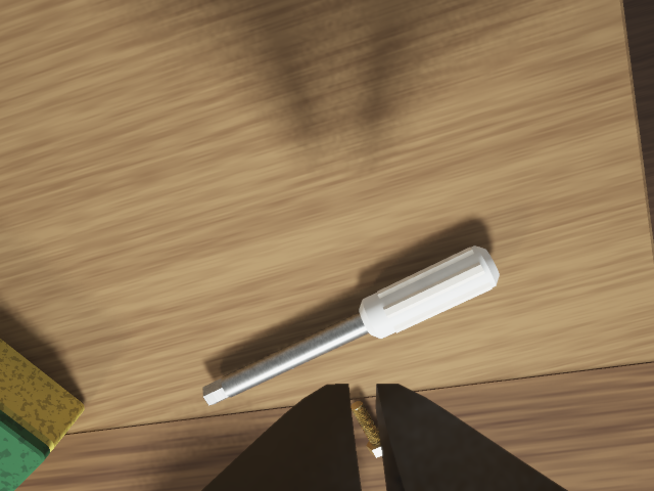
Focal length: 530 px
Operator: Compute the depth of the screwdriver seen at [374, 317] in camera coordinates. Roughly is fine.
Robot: 20 centimeters
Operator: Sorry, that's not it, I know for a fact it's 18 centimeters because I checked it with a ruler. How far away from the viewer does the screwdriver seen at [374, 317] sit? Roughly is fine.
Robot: 18 centimeters
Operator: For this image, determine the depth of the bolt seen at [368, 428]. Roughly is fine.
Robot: 20 centimeters
